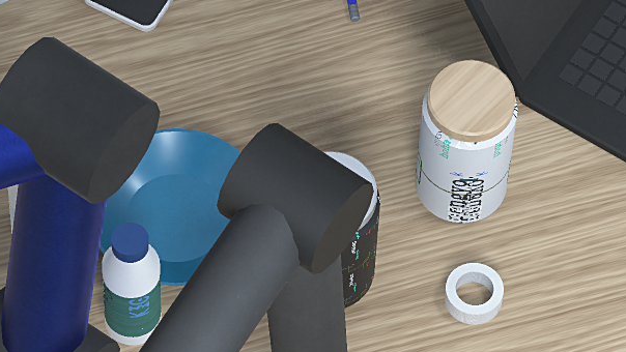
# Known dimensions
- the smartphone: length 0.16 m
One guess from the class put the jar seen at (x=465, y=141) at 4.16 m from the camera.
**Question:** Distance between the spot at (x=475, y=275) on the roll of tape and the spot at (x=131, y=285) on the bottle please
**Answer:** ~0.31 m

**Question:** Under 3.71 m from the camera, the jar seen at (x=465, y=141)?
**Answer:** yes

